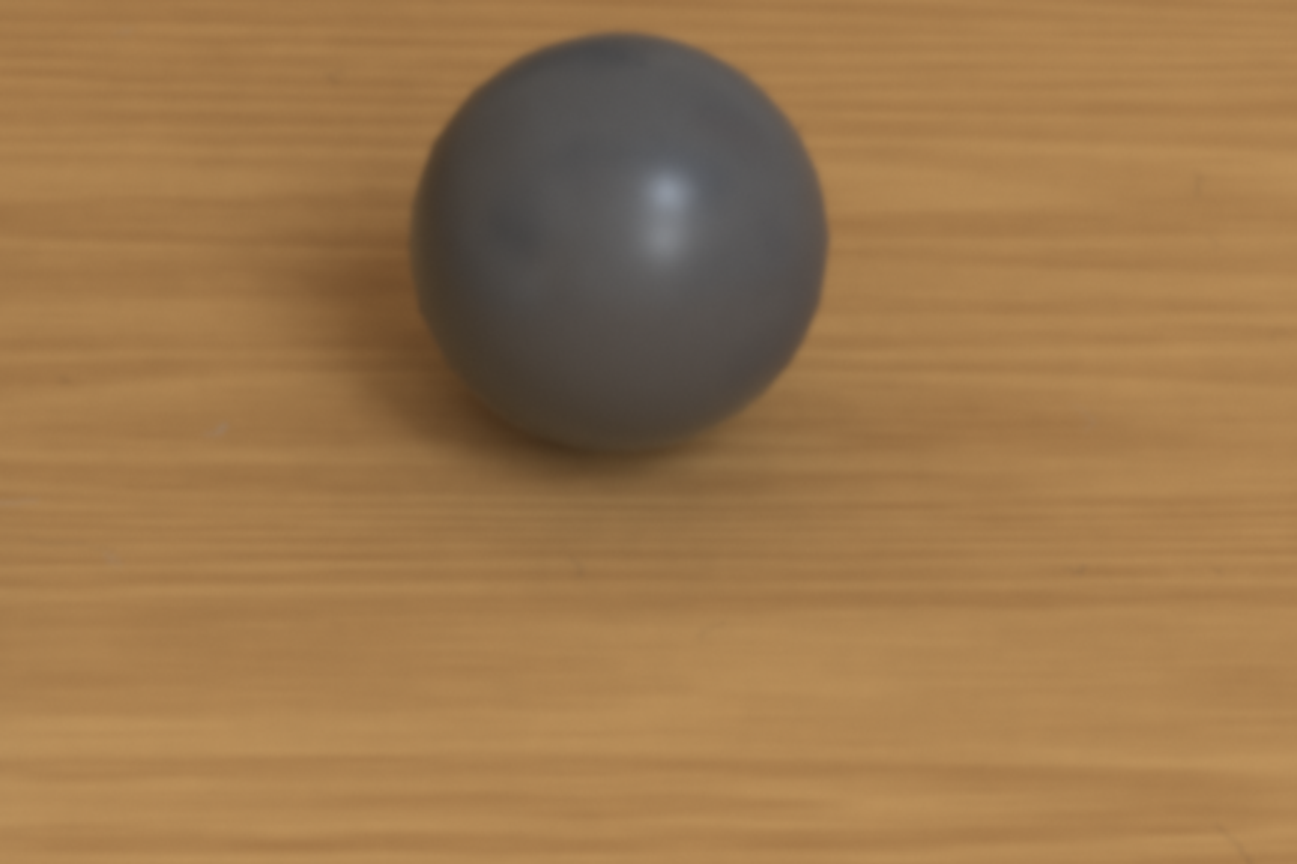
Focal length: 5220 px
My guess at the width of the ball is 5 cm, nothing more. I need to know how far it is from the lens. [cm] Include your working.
Actual size ≈ 4.2 cm
Edges: (431, 334), (806, 147)
Size in pixels = √((806 - 431)² + (334 - 147)²) = 419 px
Distance from the camera = focal length · actual size / size in pixels = 5220 · 4.2 / 419 = 52.3 cm
